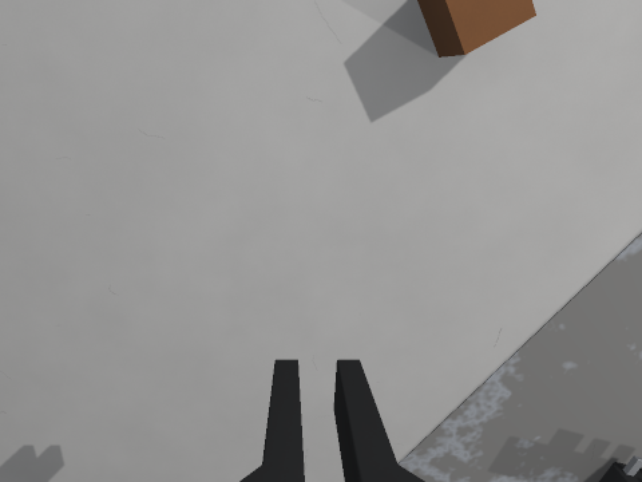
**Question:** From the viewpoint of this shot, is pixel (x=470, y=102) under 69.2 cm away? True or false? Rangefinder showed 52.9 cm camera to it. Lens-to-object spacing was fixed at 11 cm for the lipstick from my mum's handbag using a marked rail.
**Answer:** true

